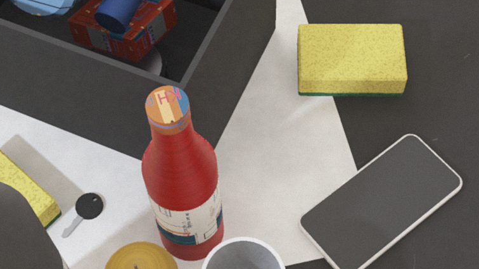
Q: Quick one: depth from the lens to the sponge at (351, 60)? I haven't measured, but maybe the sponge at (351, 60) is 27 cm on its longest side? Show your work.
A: Real size ≈ 10.7 cm
Edges: (297, 60), (405, 60)
Size in pixels = 405 − 297 = 108 px
Focal length ≈ 790 px
Depth = focal length × real size / size in pixels = 790 × 10.7 / 108 = 78.3 cm
